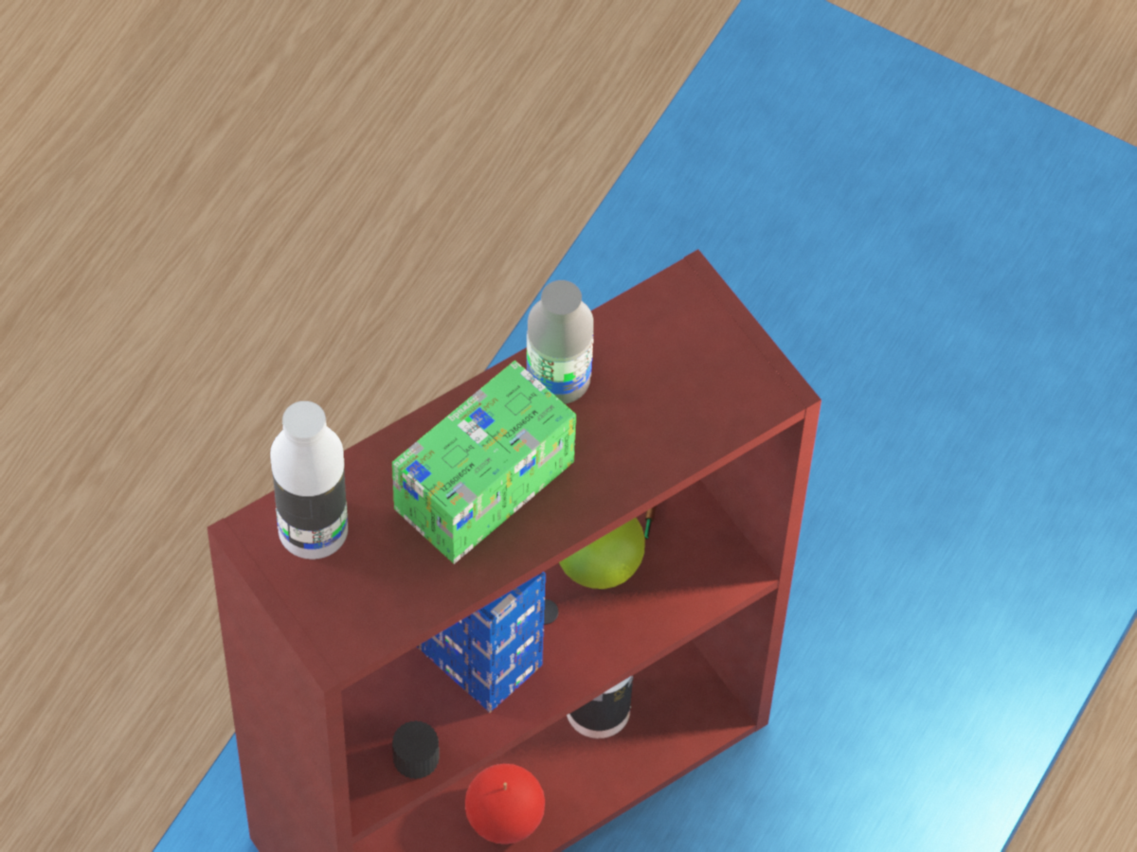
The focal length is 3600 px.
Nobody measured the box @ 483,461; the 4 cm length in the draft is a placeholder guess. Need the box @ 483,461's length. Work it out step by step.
Depth ≈ 265.7 cm
Edge pixels: (410, 523), (557, 398)
Size in pixels = √((557 - 410)² + (523 - 398)²) = 193 px
Actual size = depth × size in pixels / focal length = 265.7 × 193 / 3600 = 14.2 cm
